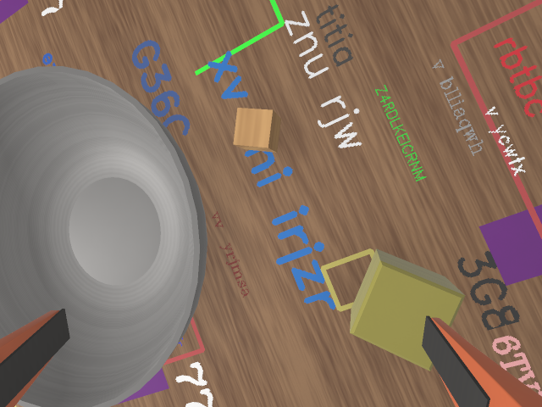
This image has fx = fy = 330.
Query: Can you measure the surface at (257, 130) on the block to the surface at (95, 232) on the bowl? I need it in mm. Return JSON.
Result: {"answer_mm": 140}
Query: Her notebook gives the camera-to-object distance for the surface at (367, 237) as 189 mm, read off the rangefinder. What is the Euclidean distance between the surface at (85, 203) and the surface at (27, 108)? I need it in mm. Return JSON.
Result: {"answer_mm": 68}
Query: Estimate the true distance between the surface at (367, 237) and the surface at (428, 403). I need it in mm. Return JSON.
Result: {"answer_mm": 96}
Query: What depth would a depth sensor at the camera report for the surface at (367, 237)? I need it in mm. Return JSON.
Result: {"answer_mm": 189}
